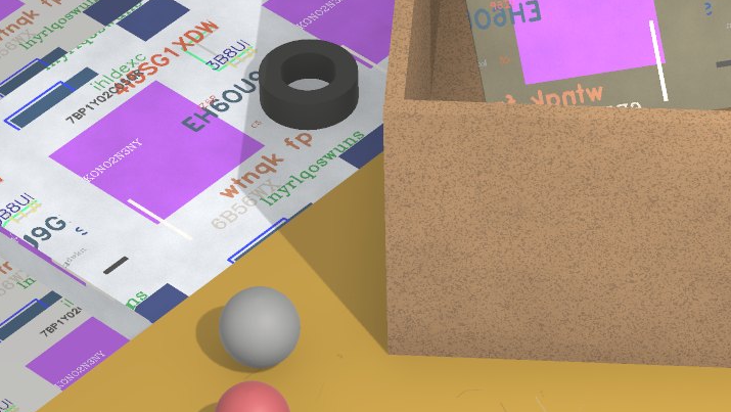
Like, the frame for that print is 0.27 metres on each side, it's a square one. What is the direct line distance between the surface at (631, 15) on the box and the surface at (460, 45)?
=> 0.19 metres
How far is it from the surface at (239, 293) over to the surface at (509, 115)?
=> 0.19 metres
